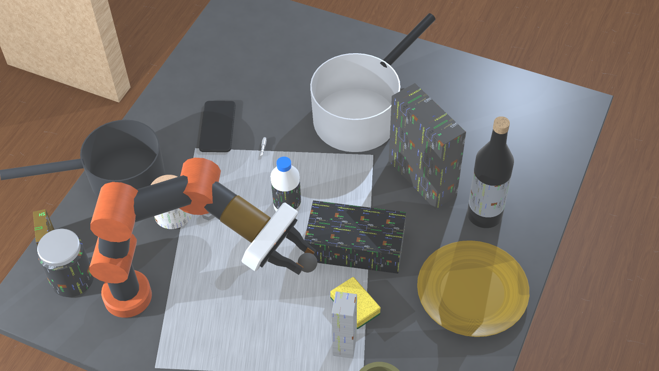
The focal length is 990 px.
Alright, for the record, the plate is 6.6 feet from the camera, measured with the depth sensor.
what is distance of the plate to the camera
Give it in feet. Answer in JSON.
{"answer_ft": 6.6}

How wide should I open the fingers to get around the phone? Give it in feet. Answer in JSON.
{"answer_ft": 0.2}

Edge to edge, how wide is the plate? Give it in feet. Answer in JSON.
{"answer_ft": 0.7}

